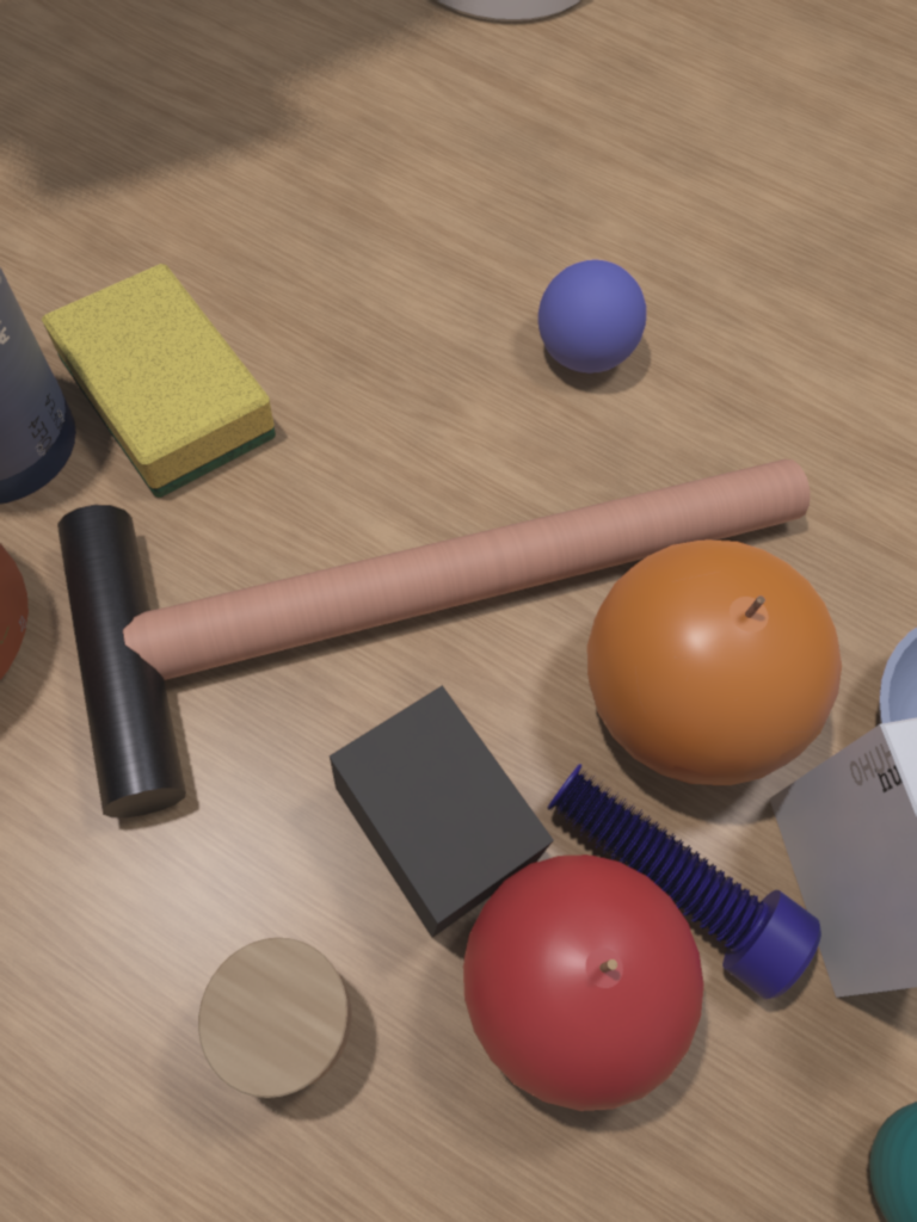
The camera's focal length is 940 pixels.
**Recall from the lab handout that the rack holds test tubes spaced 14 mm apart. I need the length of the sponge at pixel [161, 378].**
Somewhere around 88 mm.

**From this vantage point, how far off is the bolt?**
Somewhere near 298 mm.

